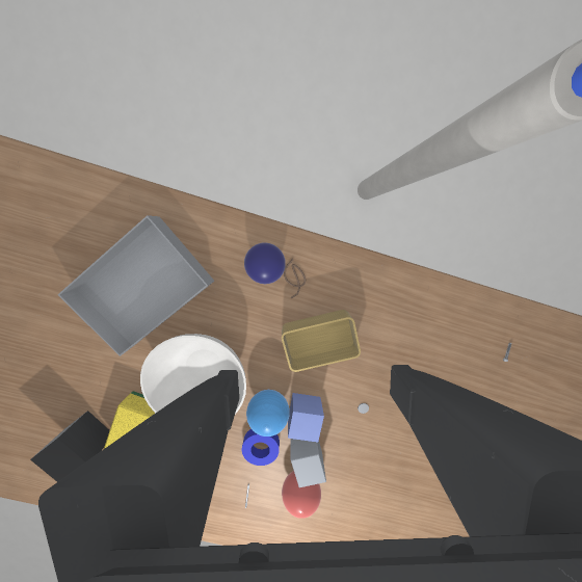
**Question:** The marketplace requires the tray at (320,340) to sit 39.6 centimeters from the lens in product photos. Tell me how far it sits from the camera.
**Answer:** 42.4 centimeters

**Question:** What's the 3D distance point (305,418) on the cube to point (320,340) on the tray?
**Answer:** 11.8 centimeters

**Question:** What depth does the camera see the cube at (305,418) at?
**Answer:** 40.4 centimeters

